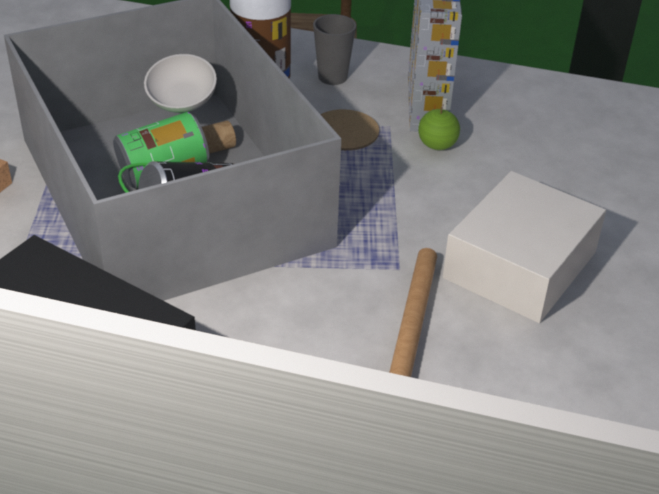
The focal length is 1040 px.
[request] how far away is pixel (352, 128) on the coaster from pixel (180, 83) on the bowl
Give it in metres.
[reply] approx. 0.26 m
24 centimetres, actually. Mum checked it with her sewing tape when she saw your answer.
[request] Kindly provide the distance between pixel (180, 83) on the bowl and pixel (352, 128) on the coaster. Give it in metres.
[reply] 0.24 m
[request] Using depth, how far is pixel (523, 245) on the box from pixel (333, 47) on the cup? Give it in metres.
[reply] approx. 0.47 m
